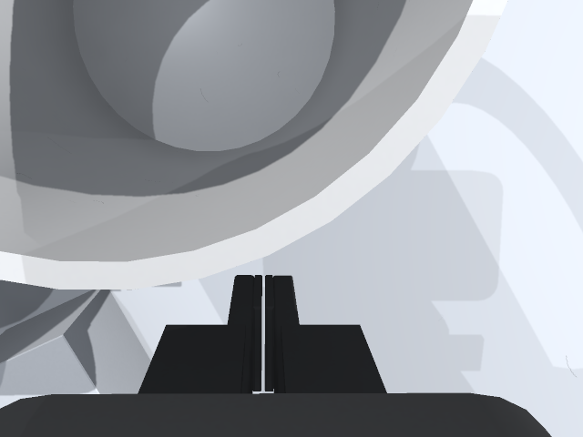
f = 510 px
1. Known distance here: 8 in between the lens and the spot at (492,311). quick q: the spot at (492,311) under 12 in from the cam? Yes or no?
Yes.
